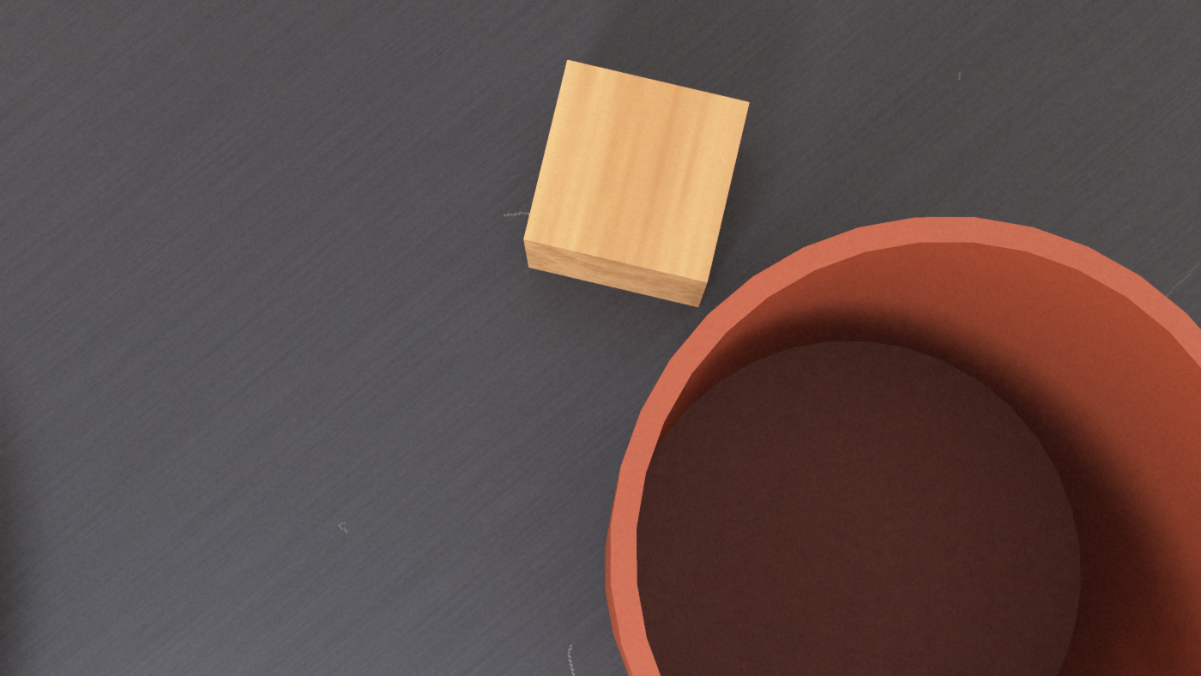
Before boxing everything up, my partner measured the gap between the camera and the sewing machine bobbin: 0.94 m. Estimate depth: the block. Roughly 0.341 m from the viewpoint.
